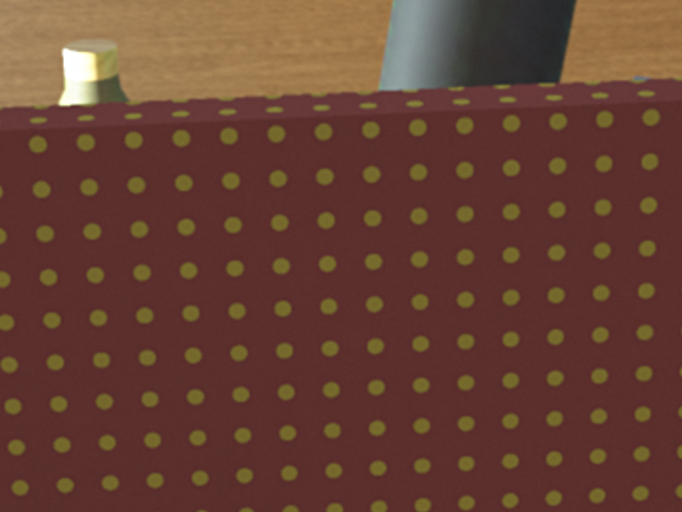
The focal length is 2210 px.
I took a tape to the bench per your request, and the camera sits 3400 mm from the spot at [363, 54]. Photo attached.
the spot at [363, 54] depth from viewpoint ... 3400 mm
